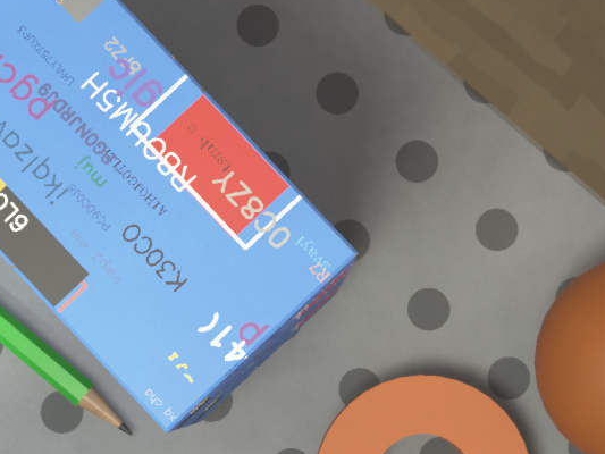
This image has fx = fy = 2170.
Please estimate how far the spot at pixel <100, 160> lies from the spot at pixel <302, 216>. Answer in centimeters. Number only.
4.8
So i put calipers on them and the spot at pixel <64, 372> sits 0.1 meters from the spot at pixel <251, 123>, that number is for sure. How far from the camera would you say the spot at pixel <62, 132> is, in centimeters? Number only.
49.5
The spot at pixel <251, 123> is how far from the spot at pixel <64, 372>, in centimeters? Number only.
10
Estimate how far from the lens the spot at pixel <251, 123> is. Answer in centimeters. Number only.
69.8
